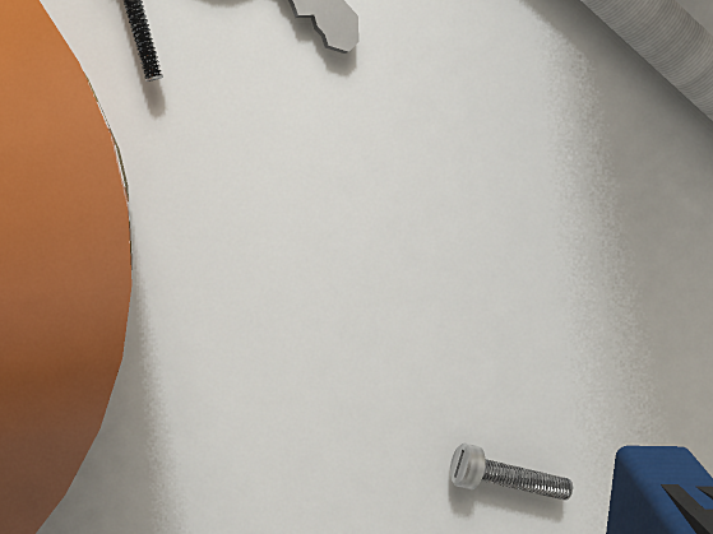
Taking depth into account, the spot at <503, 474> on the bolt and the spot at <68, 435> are 0.11m apart.
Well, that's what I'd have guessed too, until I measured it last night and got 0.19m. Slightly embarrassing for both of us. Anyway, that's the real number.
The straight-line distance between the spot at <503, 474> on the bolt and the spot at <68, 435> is 0.19m.
